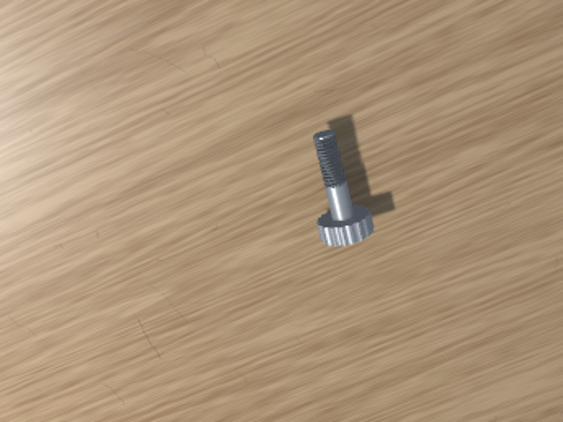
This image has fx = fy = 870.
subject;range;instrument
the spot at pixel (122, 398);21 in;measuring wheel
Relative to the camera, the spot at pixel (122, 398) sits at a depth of 21 in.
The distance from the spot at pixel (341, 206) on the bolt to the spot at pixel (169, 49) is 5 in.
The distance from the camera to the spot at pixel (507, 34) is 18 in.
